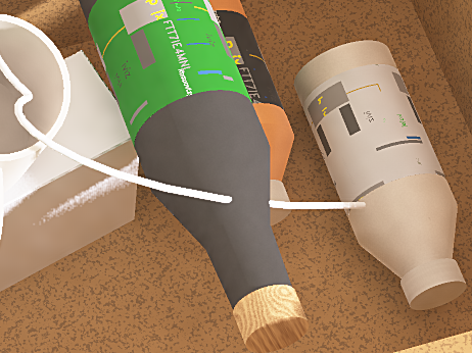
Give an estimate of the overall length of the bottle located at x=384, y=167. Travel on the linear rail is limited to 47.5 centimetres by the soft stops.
Around 14.2 centimetres.
